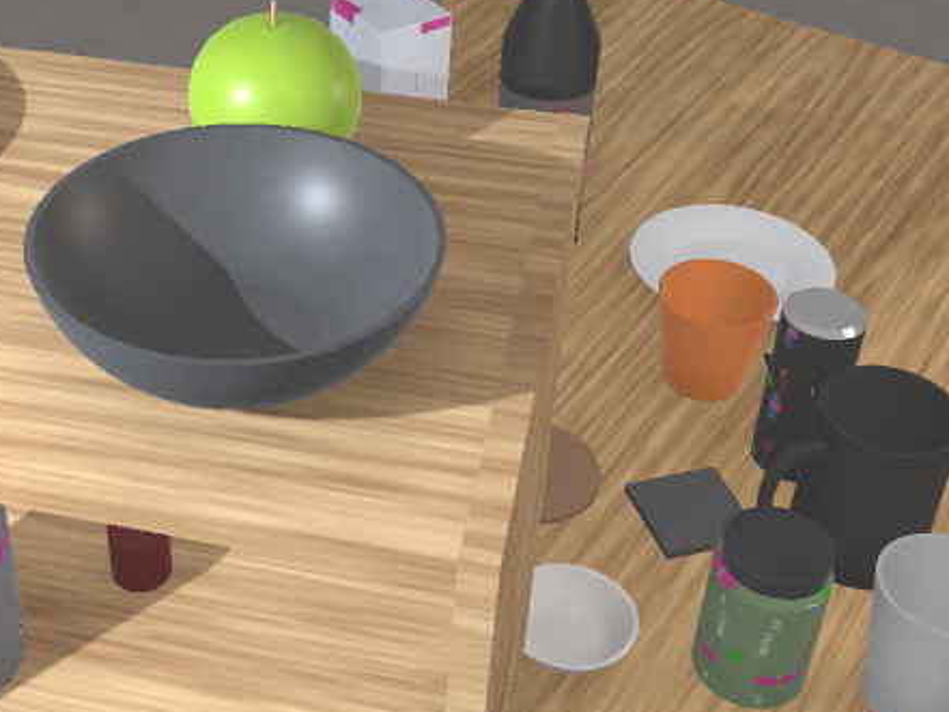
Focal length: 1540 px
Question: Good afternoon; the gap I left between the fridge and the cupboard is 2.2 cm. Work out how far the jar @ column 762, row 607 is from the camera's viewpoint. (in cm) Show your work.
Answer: Real span ≈ 6.3 cm
Endpoints: (707, 590), (820, 623)
Span in pixels = √((820 - 707)² + (623 - 590)²) = 118 px
Depth = focal length × real span / span in pixels = 1540 × 6.3 / 118 = 82.2 cm
